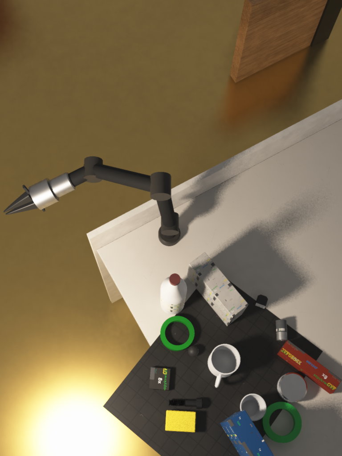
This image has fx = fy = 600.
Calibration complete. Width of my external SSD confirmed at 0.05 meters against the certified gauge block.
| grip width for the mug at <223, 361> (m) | 0.1 |
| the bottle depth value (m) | 1.67 |
